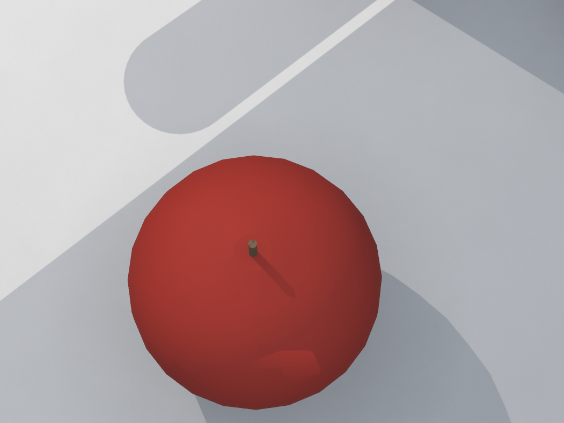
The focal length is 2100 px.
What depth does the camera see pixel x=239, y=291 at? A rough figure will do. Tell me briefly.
Pixel x=239, y=291 has a depth from the camera of 61cm.
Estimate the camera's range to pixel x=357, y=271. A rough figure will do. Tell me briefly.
In camera coordinates, pixel x=357, y=271 has a depth of 62cm.
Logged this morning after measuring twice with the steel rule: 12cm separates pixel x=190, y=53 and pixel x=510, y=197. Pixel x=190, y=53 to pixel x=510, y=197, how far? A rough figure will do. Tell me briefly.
The distance from pixel x=190, y=53 to pixel x=510, y=197 is 12cm.
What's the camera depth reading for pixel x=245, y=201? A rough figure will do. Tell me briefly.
The z-distance from the camera to pixel x=245, y=201 is 63cm.
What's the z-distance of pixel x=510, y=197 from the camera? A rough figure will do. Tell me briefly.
Pixel x=510, y=197 is at a depth of 71cm.
